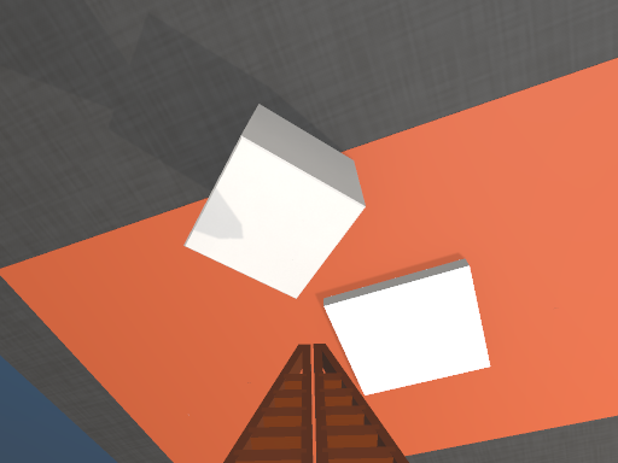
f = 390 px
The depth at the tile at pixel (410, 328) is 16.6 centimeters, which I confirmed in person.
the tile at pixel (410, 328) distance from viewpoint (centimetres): 16.6
